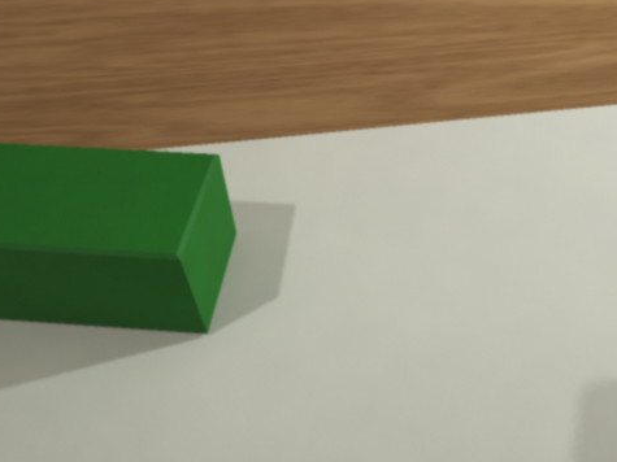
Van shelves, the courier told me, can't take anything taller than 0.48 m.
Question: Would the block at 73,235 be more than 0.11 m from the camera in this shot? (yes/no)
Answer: yes

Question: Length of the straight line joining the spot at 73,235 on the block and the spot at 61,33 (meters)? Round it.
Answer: 0.47 m

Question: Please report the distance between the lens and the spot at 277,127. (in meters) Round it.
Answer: 0.65 m

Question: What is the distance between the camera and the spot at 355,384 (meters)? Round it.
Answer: 0.16 m

